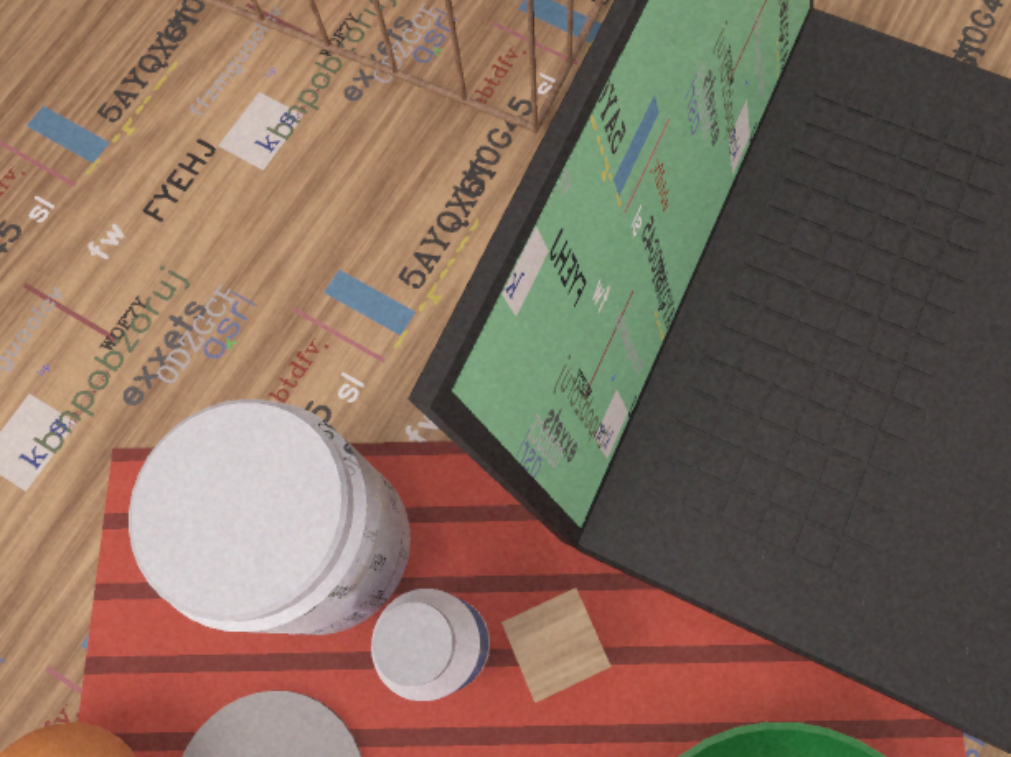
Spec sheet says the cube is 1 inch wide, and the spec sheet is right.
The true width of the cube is 1 inch.
